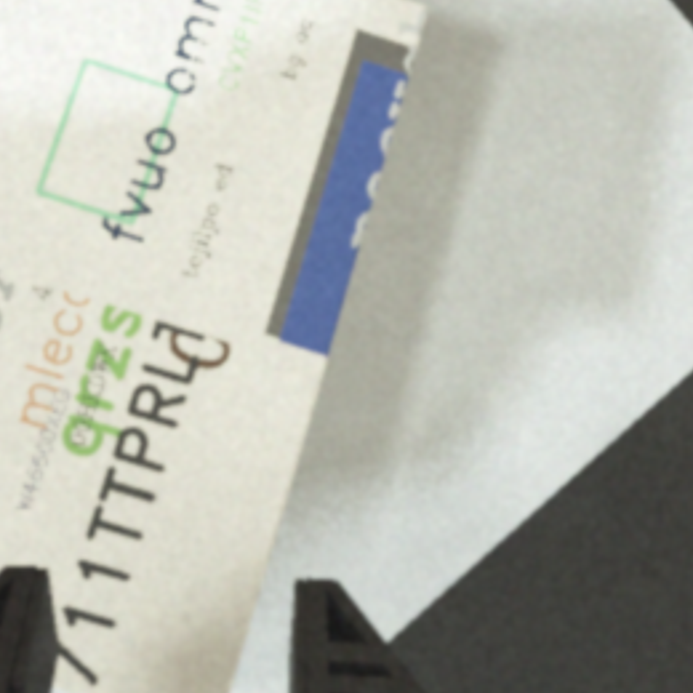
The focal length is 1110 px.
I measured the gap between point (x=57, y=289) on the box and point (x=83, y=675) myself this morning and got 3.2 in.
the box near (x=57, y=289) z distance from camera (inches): 9.4
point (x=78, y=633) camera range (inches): 9
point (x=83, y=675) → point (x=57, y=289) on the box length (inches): 3.2
